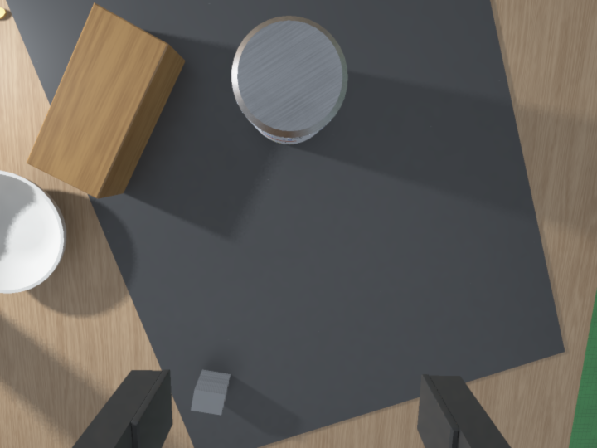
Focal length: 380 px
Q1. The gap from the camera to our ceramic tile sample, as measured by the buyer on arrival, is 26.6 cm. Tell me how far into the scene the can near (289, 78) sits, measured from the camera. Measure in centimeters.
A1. 23.9

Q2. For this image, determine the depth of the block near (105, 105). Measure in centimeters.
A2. 29.4

